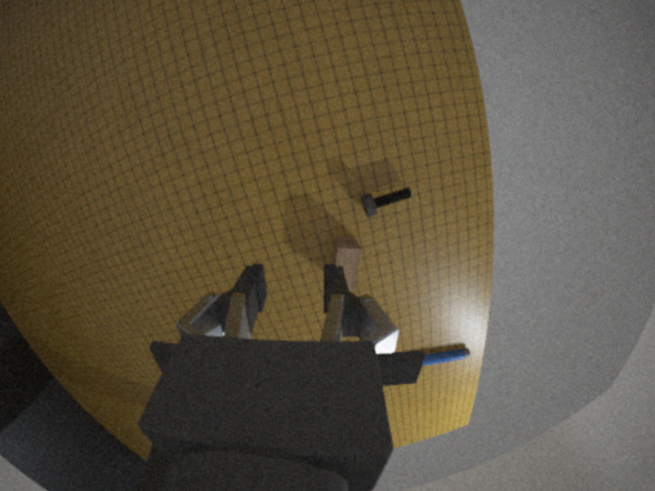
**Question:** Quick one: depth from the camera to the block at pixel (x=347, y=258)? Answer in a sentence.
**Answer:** The block at pixel (x=347, y=258) sits 29.1 cm from the camera.

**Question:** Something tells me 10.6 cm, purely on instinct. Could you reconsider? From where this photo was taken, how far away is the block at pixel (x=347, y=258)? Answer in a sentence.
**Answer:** In camera coordinates, the block at pixel (x=347, y=258) has a depth of 29.1 cm.

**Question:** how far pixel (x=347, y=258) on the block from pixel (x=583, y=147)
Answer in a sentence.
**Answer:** The direct distance between pixel (x=347, y=258) on the block and pixel (x=583, y=147) works out to 191.4 cm.

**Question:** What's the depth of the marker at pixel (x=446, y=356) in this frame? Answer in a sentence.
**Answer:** The camera is separated from the marker at pixel (x=446, y=356) by 39.5 cm.

